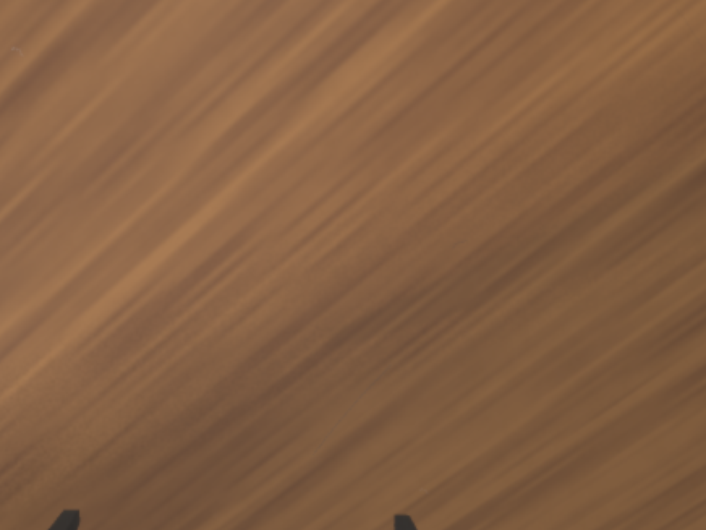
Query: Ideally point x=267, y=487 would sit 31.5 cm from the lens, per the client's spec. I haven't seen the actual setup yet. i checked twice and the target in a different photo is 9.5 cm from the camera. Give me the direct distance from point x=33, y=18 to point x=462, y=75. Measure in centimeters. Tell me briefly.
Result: From point x=33, y=18 to point x=462, y=75 it is 11.1 centimeters.
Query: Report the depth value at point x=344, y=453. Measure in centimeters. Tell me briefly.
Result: The z-distance from the camera to point x=344, y=453 is 19.4 centimeters.
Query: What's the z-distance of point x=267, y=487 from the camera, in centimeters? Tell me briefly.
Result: The z-distance from the camera to point x=267, y=487 is 19.4 centimeters.
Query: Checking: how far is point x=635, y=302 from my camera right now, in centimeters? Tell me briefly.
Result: In camera coordinates, point x=635, y=302 has a depth of 19.3 centimeters.
